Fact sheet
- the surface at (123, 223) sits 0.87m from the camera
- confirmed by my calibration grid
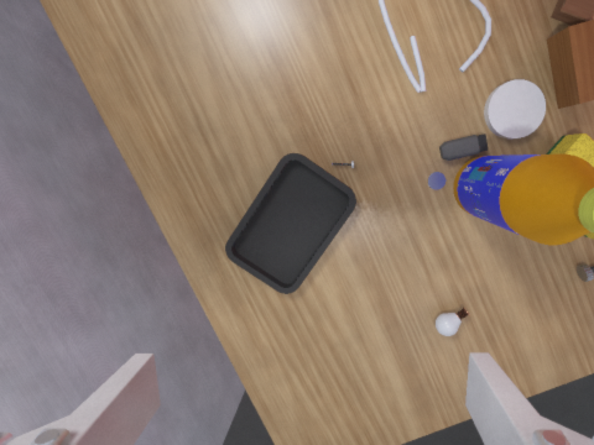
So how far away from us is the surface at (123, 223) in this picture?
0.87m
